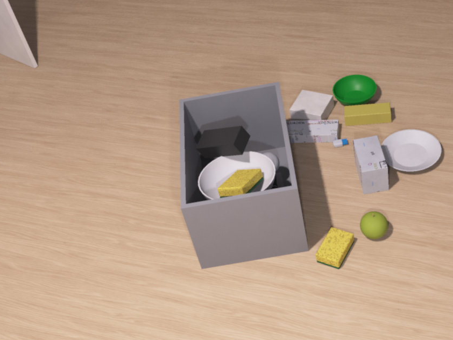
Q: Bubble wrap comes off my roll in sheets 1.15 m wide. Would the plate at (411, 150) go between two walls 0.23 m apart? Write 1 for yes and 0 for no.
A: 1
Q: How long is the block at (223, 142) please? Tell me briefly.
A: Roughly 0.13 m.
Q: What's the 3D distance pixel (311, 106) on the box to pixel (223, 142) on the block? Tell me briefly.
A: That's roughly 0.39 m.
